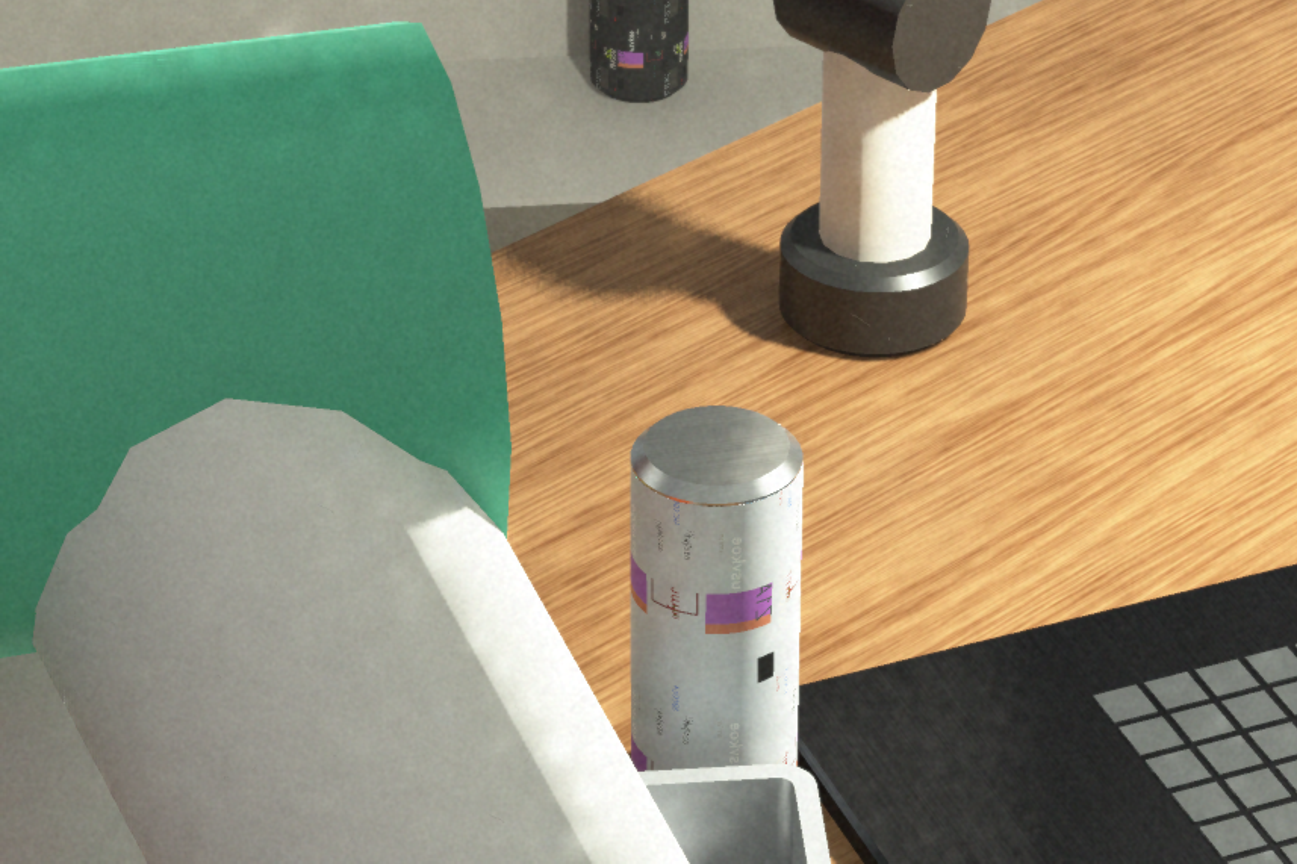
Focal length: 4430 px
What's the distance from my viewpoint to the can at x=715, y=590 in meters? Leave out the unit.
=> 1.36
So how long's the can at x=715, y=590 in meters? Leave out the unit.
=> 0.11
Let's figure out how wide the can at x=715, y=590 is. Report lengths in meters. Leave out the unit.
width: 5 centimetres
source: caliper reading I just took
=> 0.05
